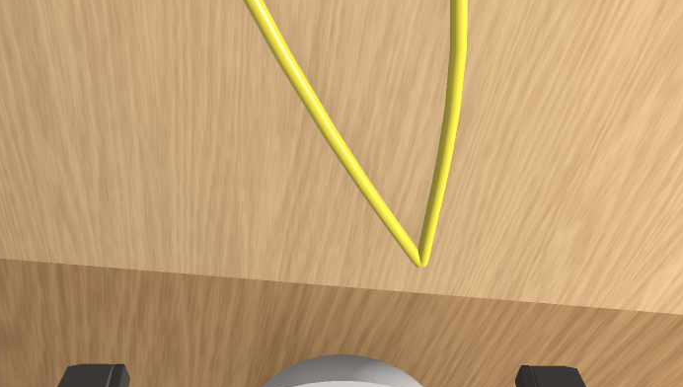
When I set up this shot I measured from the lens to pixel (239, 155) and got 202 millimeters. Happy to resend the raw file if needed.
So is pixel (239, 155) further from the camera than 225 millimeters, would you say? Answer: no
